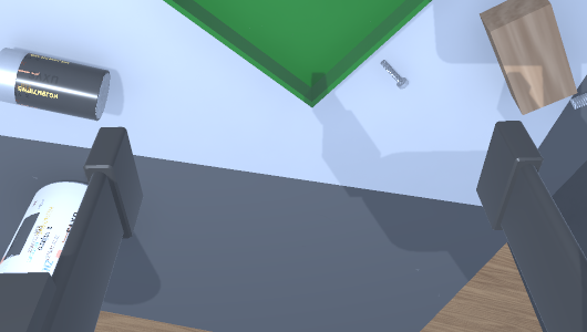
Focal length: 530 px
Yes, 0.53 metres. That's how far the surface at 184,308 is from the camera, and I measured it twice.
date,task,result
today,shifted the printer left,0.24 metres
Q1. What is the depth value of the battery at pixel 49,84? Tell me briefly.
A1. Depth: 0.315 metres.

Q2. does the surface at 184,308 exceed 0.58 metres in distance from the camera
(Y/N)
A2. N.

